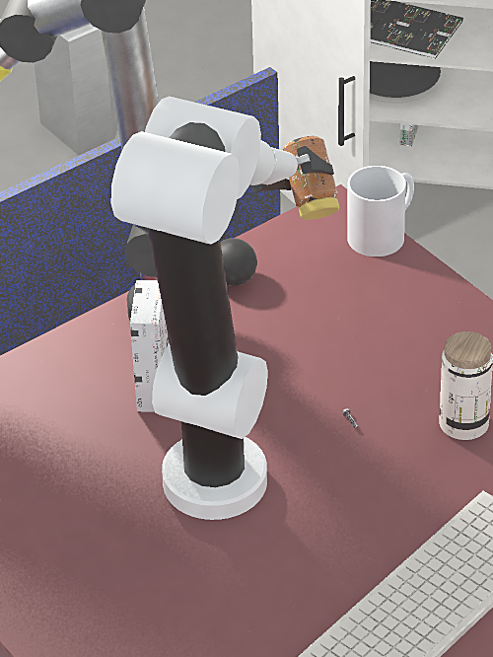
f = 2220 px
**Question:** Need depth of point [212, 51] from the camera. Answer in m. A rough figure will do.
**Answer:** 5

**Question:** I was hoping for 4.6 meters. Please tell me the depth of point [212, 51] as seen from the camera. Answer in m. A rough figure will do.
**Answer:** 5

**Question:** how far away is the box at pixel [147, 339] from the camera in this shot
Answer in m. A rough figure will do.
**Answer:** 3.1

